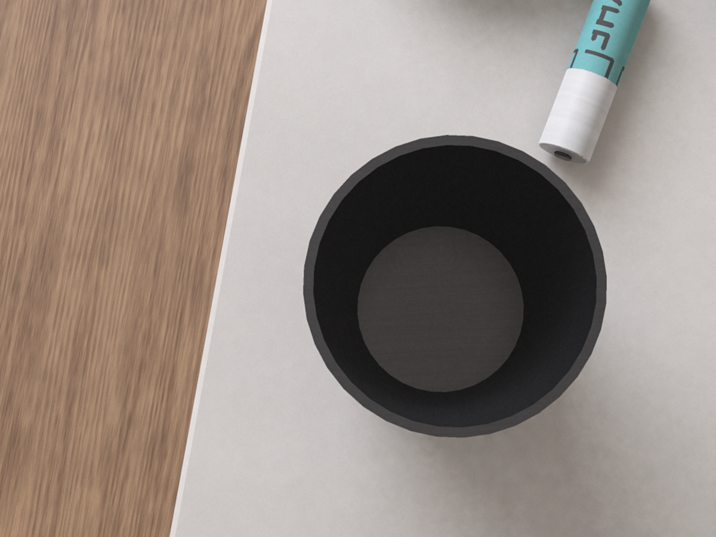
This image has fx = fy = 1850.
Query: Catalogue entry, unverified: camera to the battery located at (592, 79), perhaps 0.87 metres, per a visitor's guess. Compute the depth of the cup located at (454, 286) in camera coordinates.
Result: 0.631 metres.
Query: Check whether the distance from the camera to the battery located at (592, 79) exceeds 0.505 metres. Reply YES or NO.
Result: YES.
